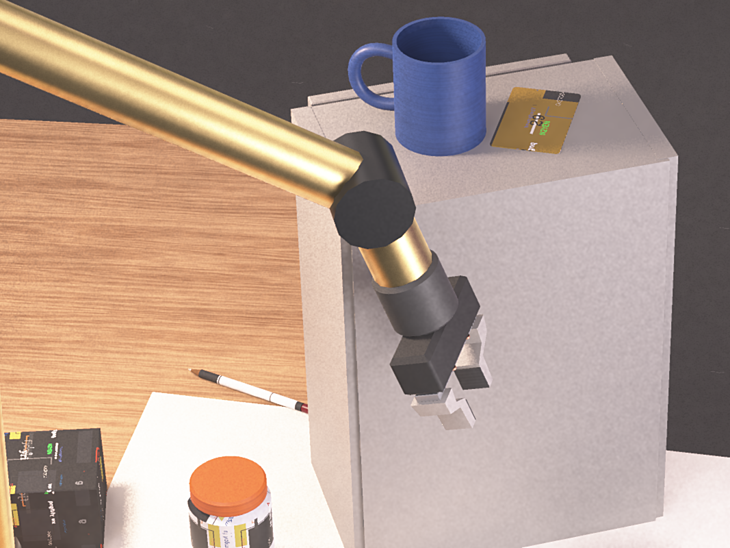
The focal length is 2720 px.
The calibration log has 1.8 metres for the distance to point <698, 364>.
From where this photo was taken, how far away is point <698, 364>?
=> 1.8 metres
